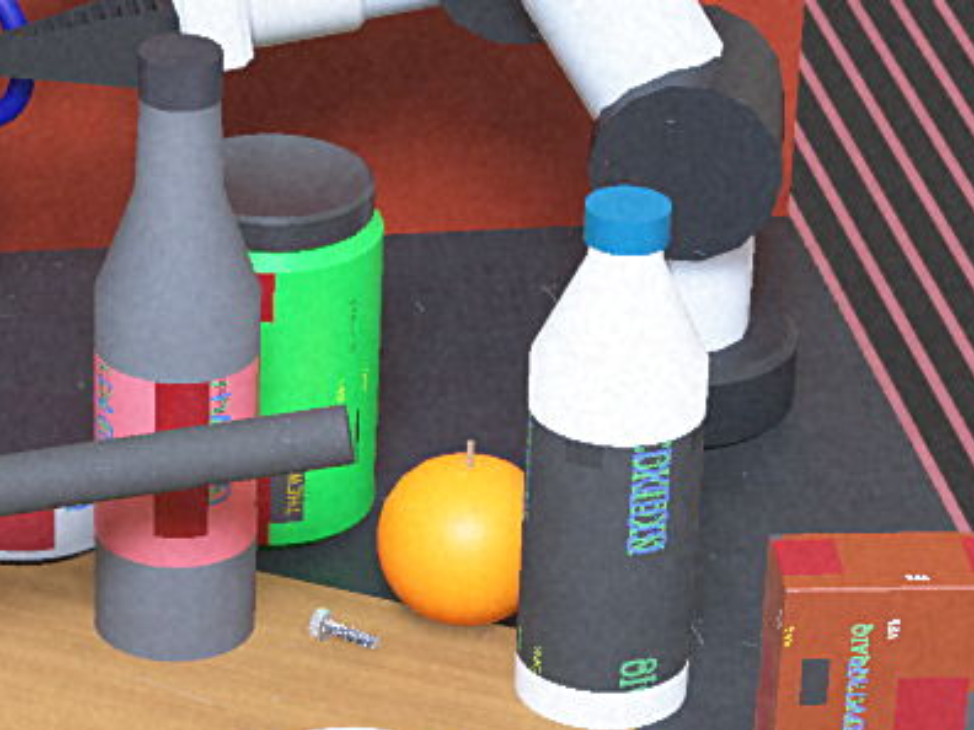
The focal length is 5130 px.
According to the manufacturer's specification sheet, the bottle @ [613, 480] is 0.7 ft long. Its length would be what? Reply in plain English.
The overall length of the bottle @ [613, 480] works out to 0.7 ft.
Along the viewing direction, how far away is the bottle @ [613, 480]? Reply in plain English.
Relative to the camera, the bottle @ [613, 480] sits at a depth of 6.3 ft.
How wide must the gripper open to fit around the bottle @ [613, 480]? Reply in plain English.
Width-wise, the bottle @ [613, 480] comes in at 0.2 ft.
